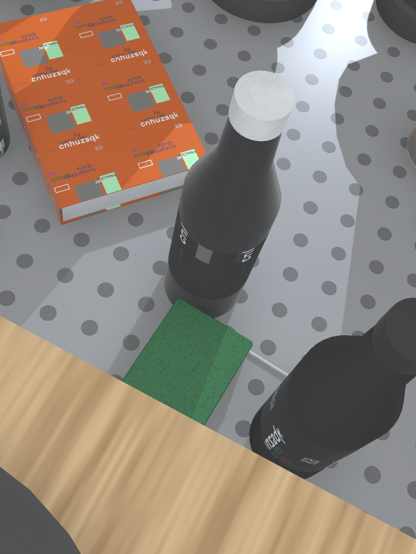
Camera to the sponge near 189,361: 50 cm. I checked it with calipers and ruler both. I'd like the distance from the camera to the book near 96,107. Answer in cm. 57.4 cm
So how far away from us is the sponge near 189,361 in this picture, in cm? 50 cm
